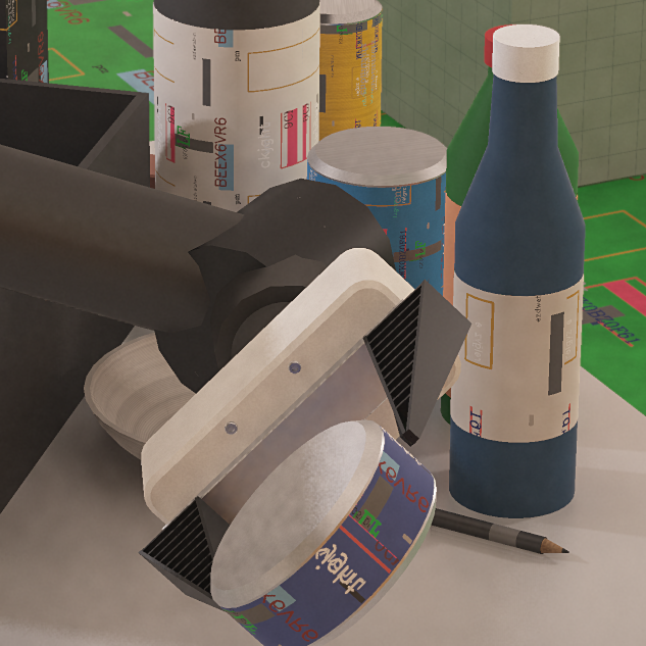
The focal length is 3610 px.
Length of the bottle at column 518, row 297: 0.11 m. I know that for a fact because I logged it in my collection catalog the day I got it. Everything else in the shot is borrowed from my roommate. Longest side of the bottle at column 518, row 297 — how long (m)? 0.11 m
